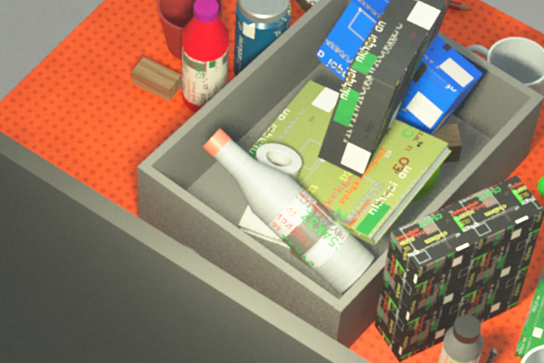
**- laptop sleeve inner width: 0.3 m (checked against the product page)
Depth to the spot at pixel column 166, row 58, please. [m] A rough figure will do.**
2.3 m.

